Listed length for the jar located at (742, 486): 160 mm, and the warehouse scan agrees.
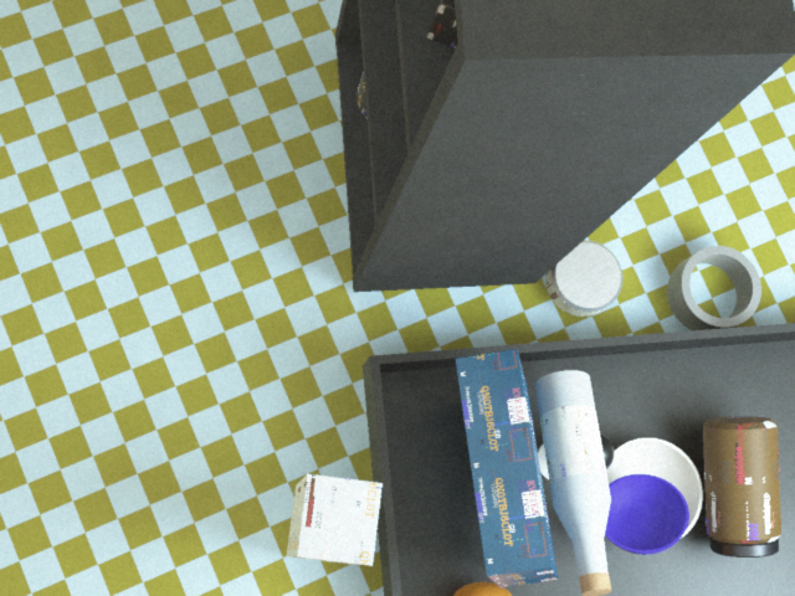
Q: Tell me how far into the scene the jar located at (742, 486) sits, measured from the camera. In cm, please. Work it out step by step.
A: True span ~ 16.0 cm (as stated)
Endpoints: (739, 416), (744, 556)
Span in the image = sqrt((744 - 739)**2 + (556 - 416)**2) = 140 px
Focal length ~ 1230 px
Distance from the camera = focal length * true span / span in the image = 1230 * 16.0 / 140 = 140.6 cm
